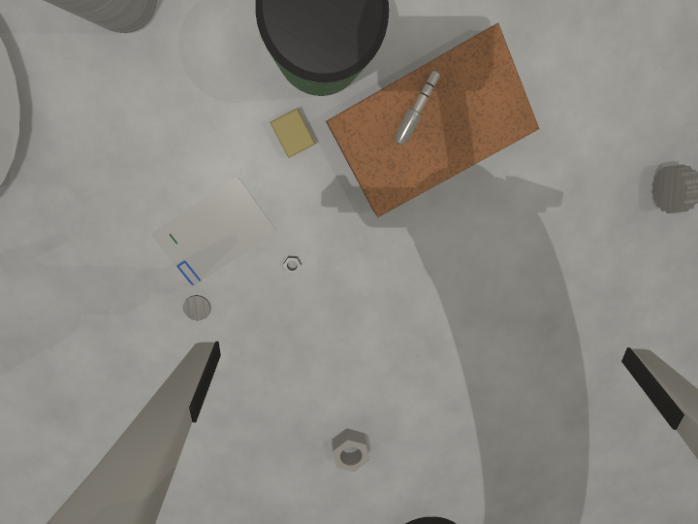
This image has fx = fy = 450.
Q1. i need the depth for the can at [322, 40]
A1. 22 centimetres

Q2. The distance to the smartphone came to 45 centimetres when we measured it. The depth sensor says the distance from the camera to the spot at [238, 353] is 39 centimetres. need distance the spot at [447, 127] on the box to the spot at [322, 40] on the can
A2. 13 centimetres

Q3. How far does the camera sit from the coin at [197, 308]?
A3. 37 centimetres

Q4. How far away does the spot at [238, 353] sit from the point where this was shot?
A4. 39 centimetres

